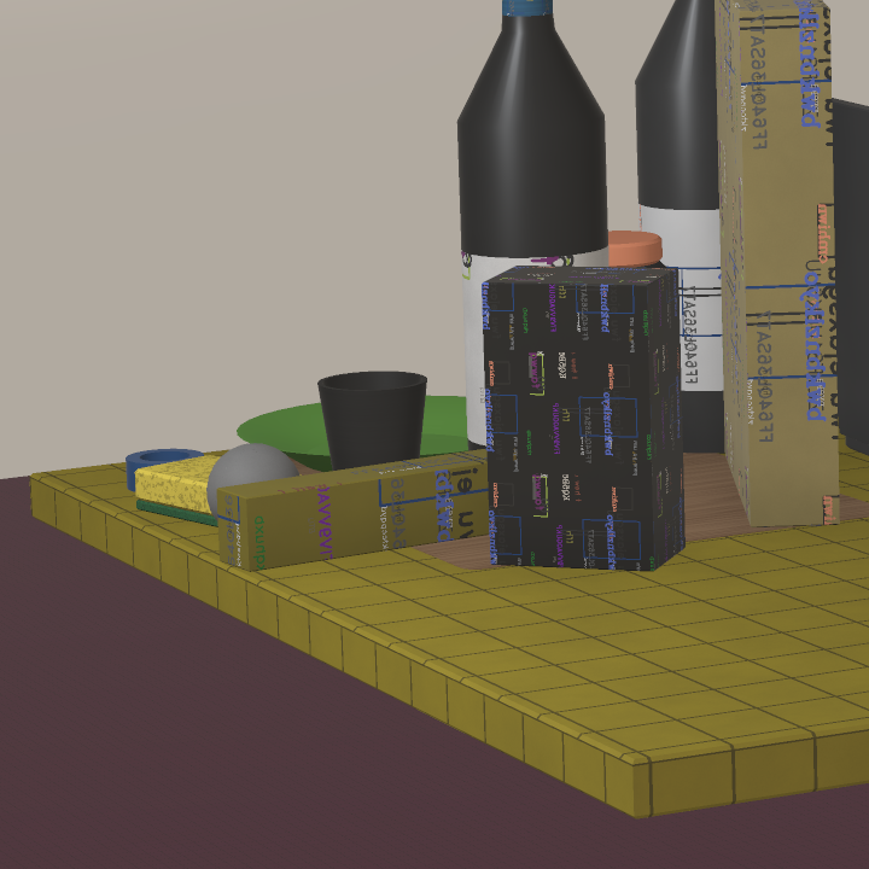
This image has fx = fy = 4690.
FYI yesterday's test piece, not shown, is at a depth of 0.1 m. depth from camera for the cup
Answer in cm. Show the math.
Actual size ≈ 6.0 cm
Endpoints: (324, 424), (424, 409)
Size in the image = √((424 - 324)² + (424 - 409)²) = 101 px
Distance from the camera = focal length · actual size / size in the image = 4690 · 6.0 / 101 = 278.6 cm
